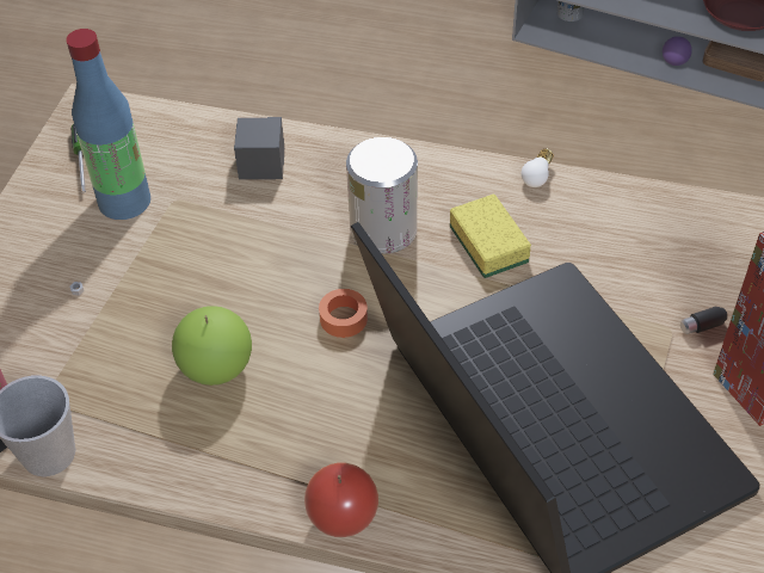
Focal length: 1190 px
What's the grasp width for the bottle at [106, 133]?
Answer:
0.2 ft
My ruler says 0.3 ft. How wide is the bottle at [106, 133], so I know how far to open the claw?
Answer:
0.3 ft
